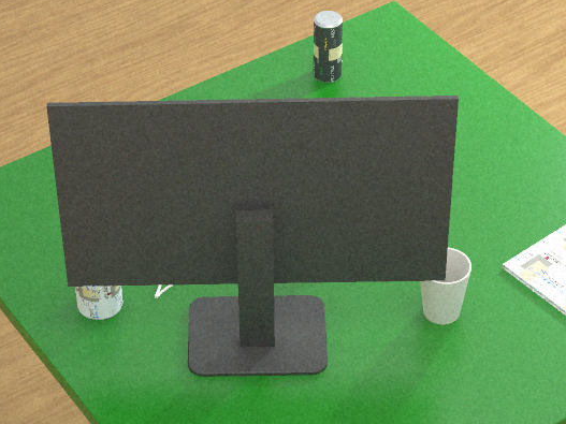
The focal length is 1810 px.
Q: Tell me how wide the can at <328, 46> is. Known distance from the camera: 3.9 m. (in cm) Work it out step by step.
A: Distance ≈ 390.0 cm (your figure)
Edge pixels: (314, 46), (342, 46)
Size in the image = 342 - 314 = 28 px
Actual size = distance · size in the image / focal length = 390.0 · 28 / 1810 = 6.0 cm
